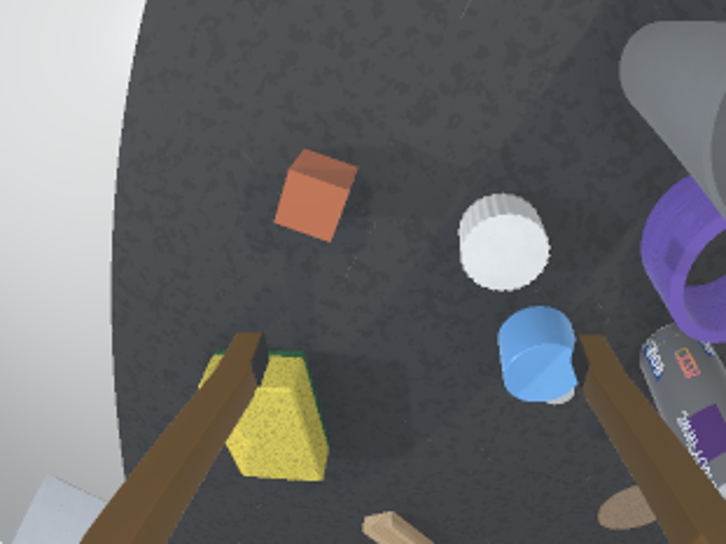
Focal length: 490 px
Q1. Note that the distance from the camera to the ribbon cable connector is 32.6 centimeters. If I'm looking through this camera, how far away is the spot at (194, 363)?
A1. 36 centimeters

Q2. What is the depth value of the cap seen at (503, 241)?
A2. 24.3 centimeters

